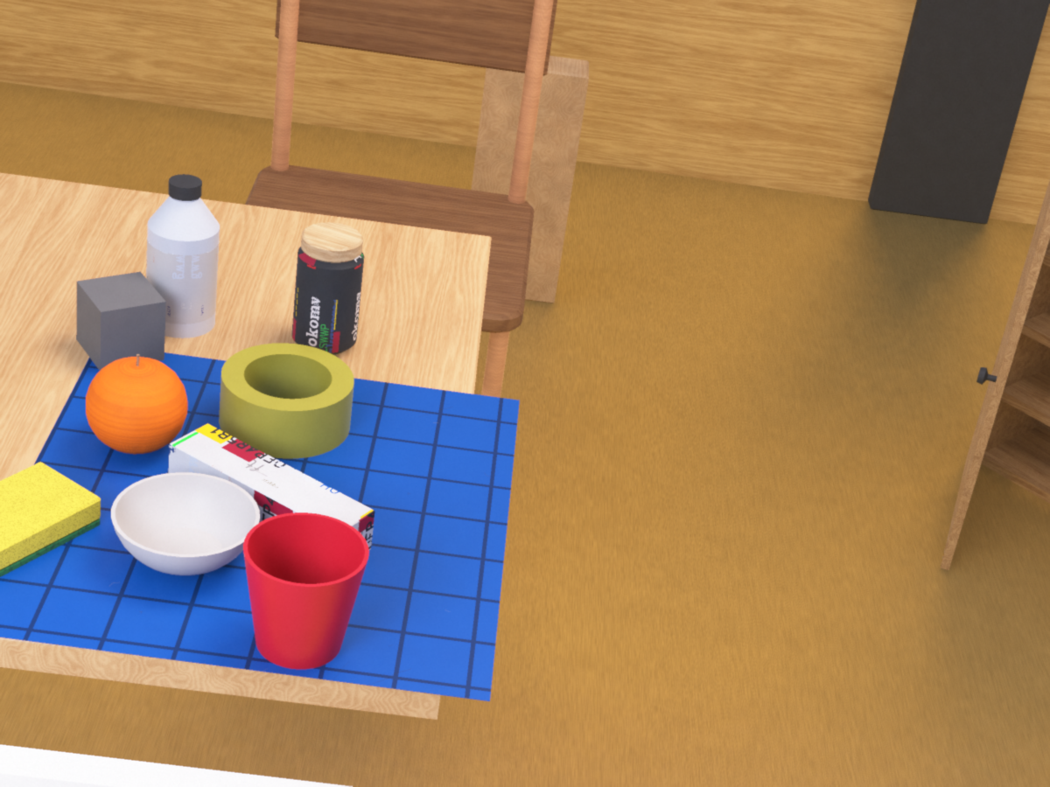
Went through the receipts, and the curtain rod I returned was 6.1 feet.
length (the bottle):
0.5 feet.
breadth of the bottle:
0.2 feet.
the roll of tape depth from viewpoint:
5 feet.
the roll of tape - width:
0.4 feet.
